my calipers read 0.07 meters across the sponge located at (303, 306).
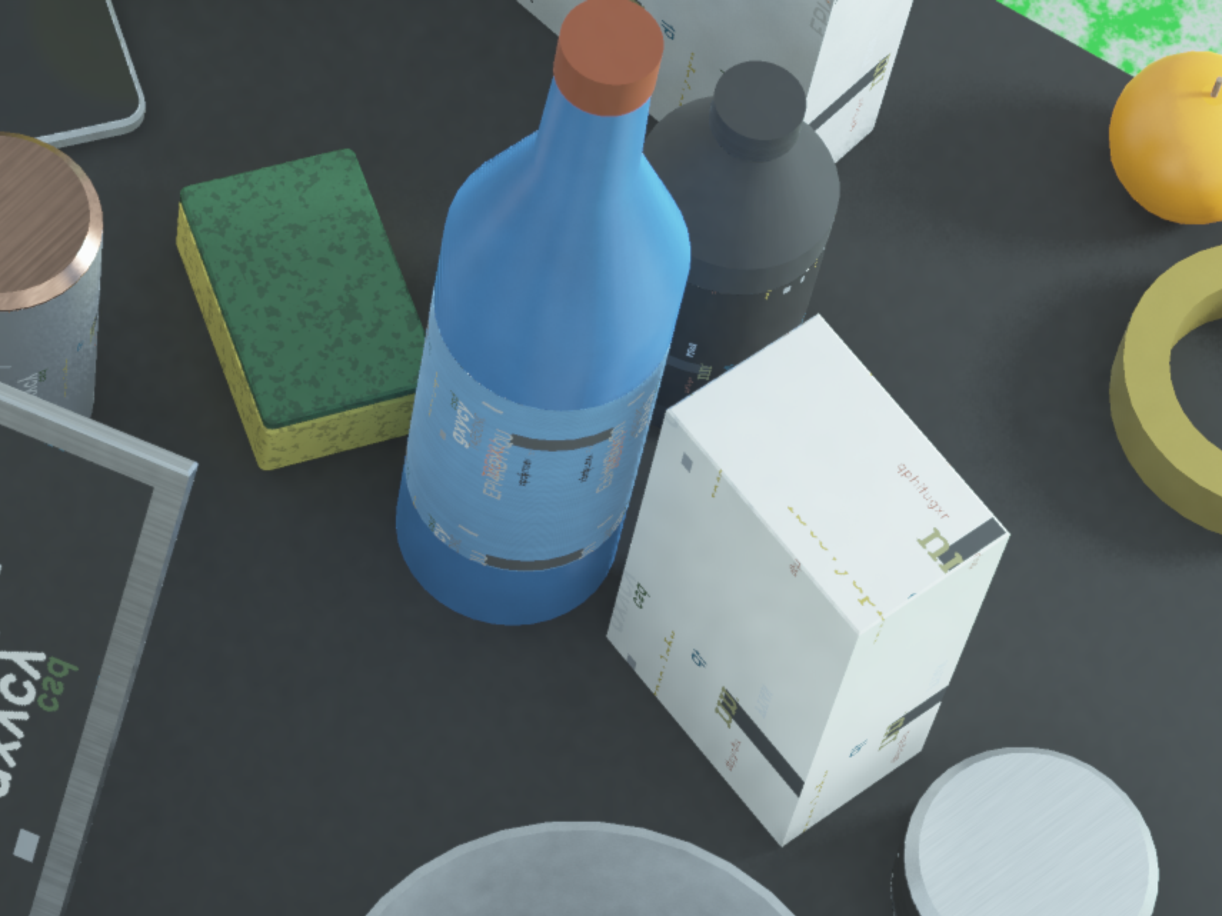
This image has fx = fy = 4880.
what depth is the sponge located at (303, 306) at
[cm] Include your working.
Physical size: about 7.0 cm (as stated)
Edge pixels: (213, 340), (401, 271)
Apparent size = sqrt((401 - 213)^2 + (340 - 271)^2) = 200 px
Depth = focal length * physical size / apparent size = 4880 * 7.0 / 200 = 170.8 cm
